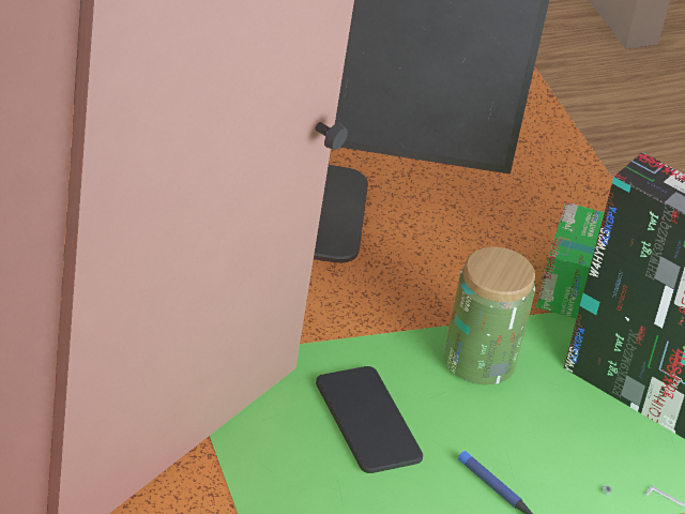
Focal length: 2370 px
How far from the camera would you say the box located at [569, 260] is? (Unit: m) 2.68
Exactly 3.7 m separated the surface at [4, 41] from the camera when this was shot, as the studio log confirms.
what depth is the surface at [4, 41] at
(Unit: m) 3.7
